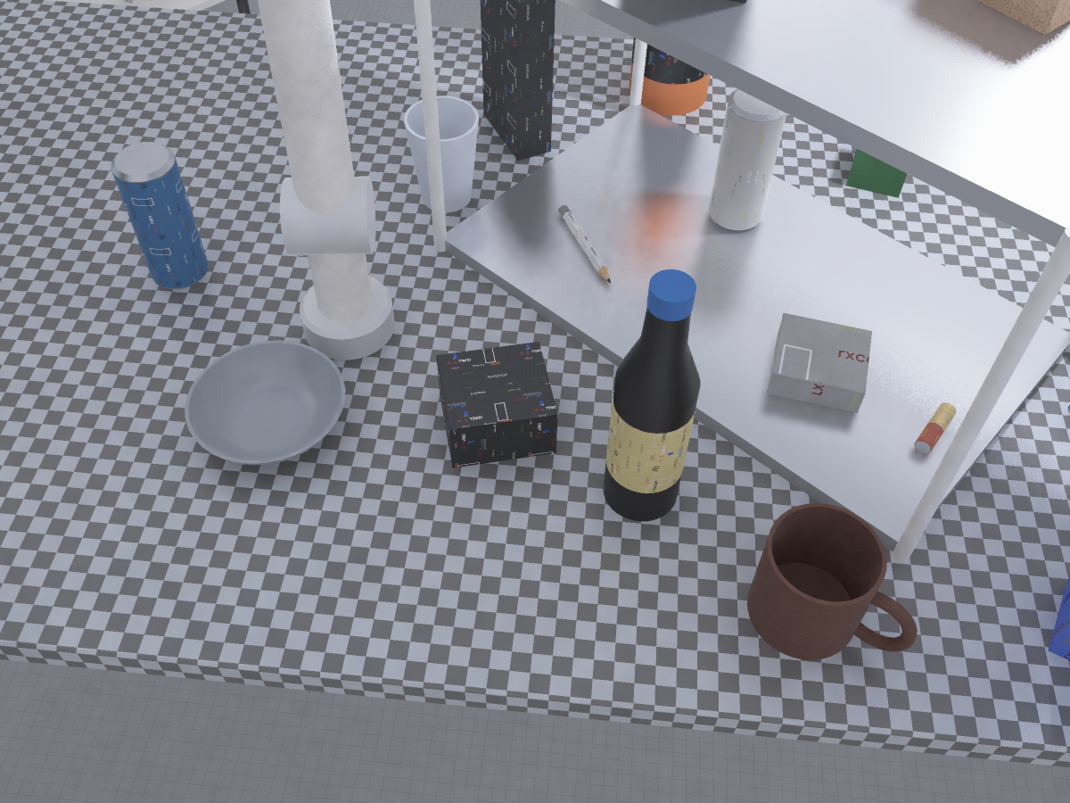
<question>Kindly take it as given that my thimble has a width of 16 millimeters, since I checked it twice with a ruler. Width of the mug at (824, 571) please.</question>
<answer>About 93 millimeters</answer>
